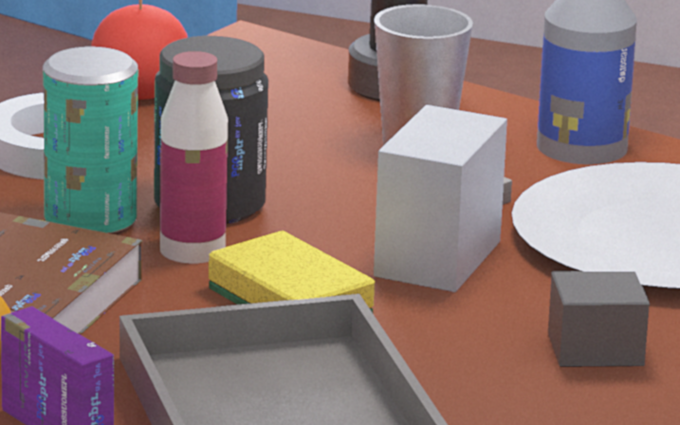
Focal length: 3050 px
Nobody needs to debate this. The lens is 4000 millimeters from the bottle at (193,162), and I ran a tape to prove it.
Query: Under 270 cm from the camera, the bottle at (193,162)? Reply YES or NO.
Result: NO.
